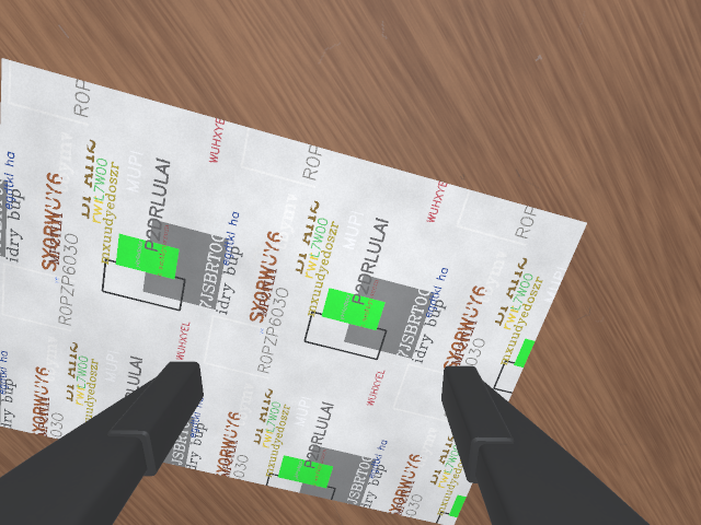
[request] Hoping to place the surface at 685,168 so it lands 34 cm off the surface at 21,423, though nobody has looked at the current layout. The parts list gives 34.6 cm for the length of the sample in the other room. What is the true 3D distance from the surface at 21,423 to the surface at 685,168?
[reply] About 39.8 cm
